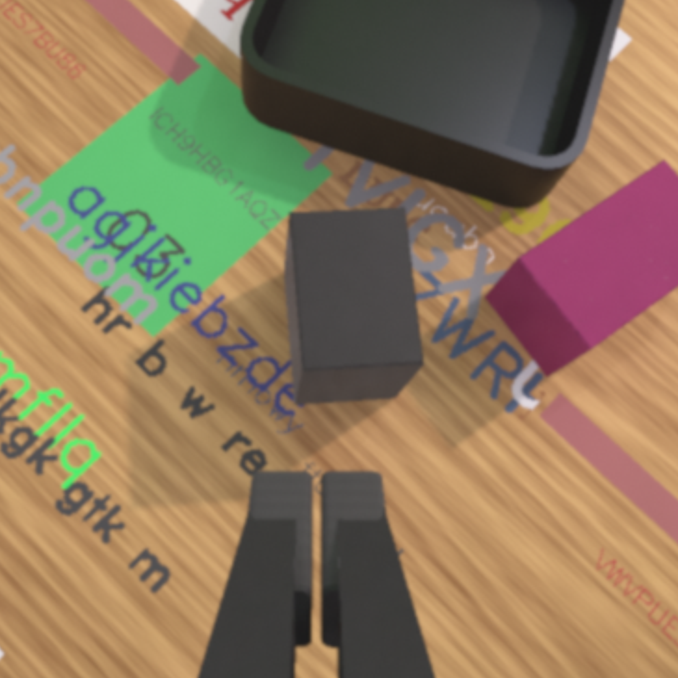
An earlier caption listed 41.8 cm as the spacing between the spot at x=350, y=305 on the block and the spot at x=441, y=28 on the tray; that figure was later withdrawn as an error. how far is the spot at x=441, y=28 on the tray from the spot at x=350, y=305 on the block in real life 11.6 cm
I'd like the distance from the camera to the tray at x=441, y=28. 23.3 cm
